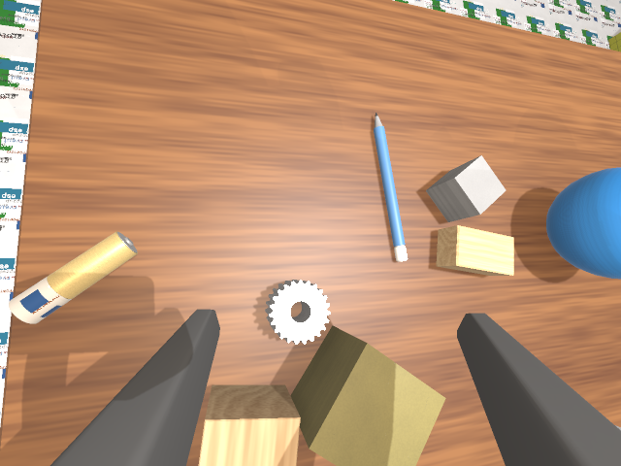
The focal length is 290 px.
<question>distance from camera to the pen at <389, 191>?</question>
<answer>18.4 cm.</answer>
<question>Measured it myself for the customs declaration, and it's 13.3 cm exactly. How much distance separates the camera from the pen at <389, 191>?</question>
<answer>13.3 cm.</answer>
